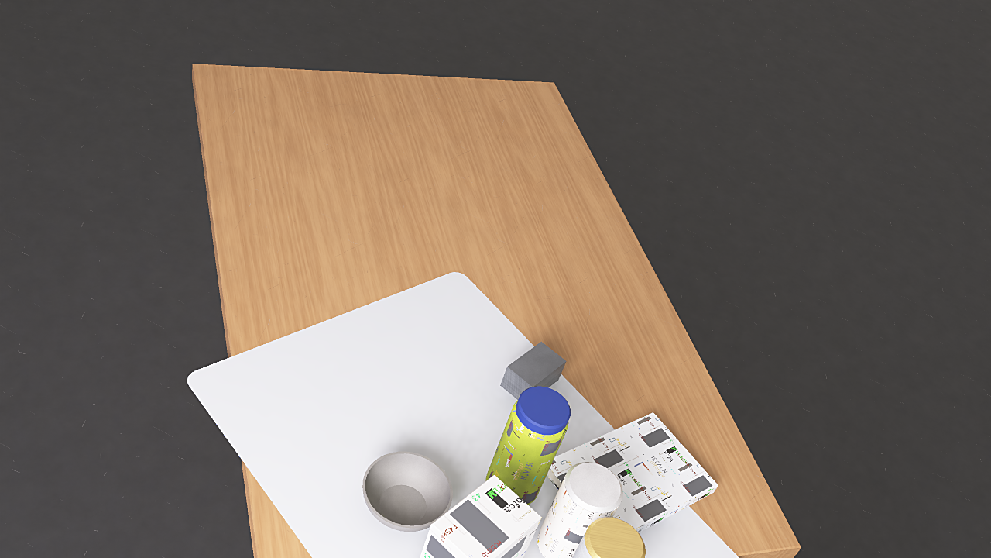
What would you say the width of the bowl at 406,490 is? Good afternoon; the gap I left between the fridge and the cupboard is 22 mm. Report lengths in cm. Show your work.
Distance ~ 118.8 cm
Opposite edges: (363, 491), (452, 491)
Size in pixels = 452 - 363 = 89 px
Focal length ~ 1040 px
True size = distance * size in pixels / focal length = 118.8 * 89 / 1040 = 10.2 cm
